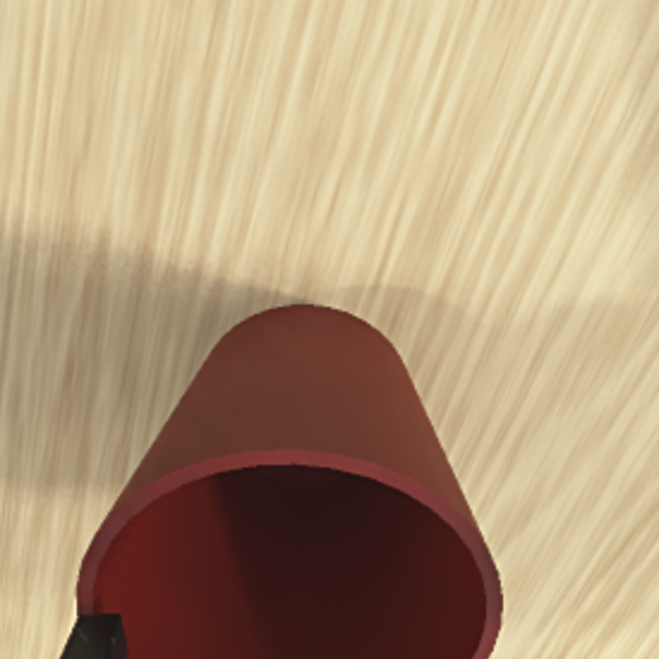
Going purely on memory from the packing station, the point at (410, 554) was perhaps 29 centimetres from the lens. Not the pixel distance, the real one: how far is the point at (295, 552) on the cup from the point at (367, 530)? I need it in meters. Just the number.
0.019
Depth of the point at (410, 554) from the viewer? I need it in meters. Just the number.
0.194
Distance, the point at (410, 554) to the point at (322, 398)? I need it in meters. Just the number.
0.058
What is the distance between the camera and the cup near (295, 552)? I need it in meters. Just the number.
0.211
